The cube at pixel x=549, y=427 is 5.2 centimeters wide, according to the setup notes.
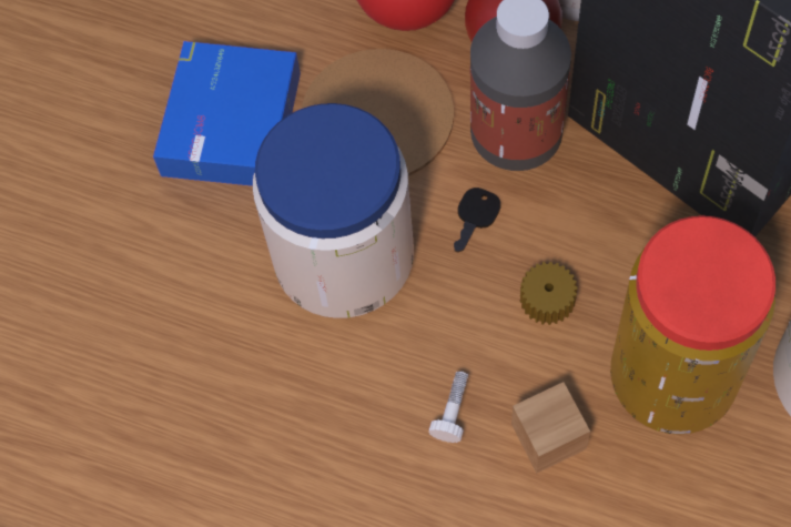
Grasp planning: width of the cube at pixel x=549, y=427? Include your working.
True size ≈ 5.2 cm, as given
No estimate is needed, so the answer is 5.2 cm.
